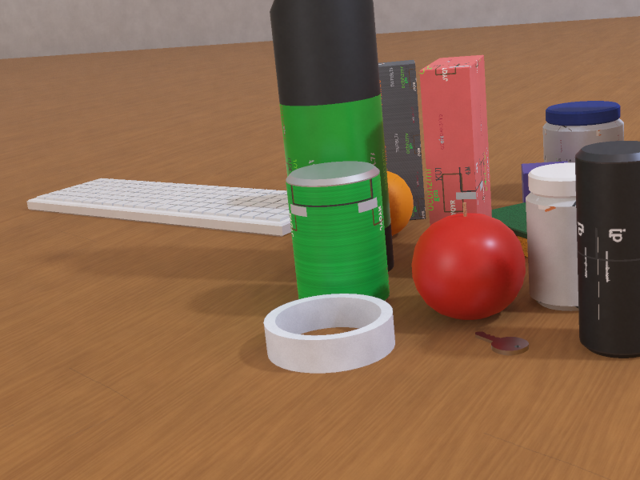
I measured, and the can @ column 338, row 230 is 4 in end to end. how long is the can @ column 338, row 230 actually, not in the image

4 in

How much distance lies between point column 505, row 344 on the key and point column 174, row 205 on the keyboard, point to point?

~21 in

